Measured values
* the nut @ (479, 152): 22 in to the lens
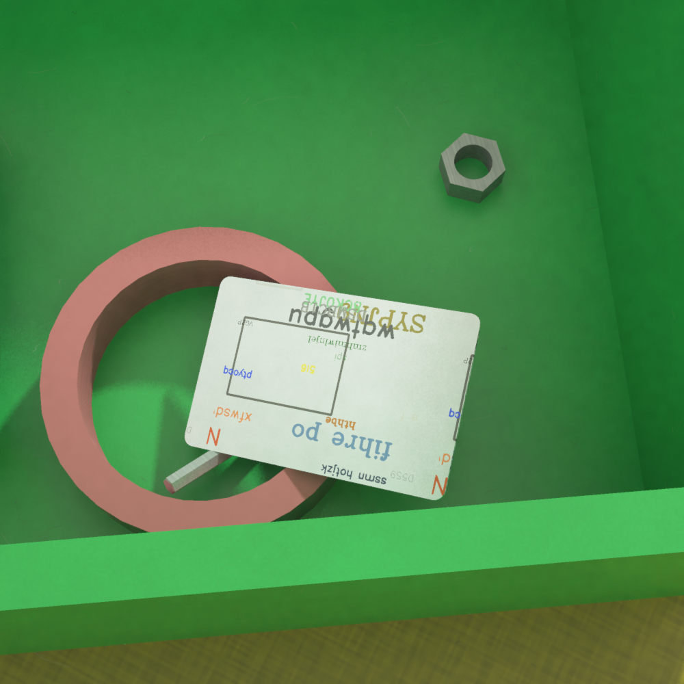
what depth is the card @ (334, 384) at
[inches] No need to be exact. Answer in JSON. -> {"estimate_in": 19}
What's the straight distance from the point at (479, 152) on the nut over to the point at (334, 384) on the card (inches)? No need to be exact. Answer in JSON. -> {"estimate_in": 6}
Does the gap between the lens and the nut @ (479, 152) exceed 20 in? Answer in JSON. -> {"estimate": true}
